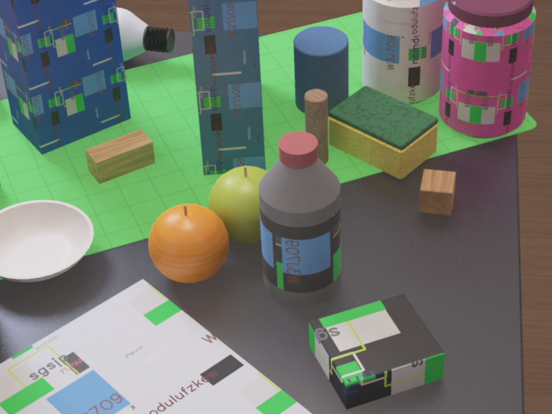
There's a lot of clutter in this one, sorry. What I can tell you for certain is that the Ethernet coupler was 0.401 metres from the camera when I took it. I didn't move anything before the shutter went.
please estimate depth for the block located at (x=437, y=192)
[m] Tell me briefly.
That's 1.149 metres.
